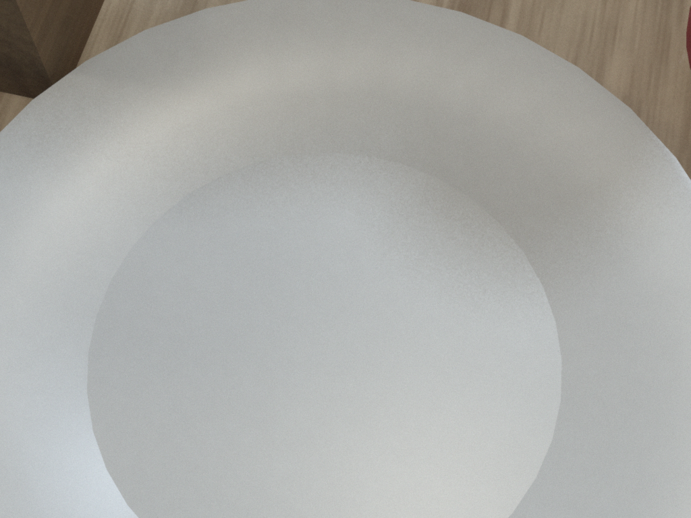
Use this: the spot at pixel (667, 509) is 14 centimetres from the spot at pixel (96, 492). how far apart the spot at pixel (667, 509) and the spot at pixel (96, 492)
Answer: 14 centimetres.
